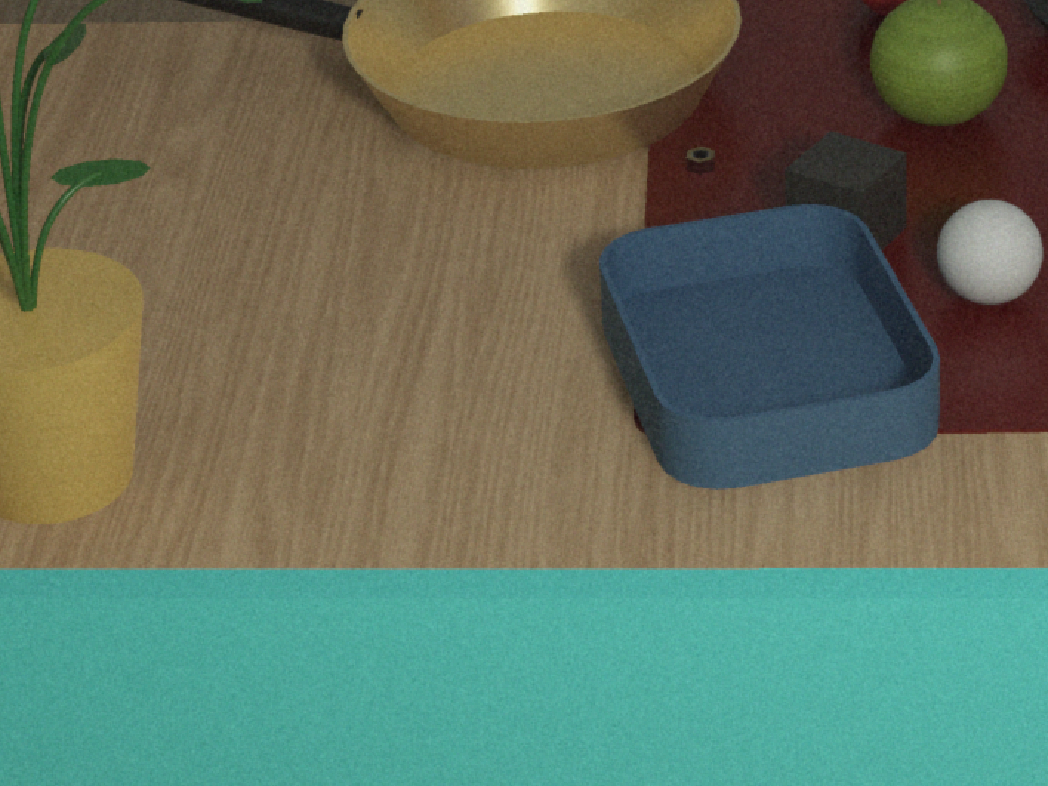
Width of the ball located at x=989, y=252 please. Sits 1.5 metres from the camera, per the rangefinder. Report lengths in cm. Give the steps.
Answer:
Distance ≈ 150.0 cm (your figure)
Edges: (937, 252), (1041, 252)
Size in pixels = 1041 − 937 = 104 px
Focal length ≈ 3240 px
Real size = distance × size in pixels ÷ focal length = 150.0 × 104 ÷ 3240 = 4.8 cm
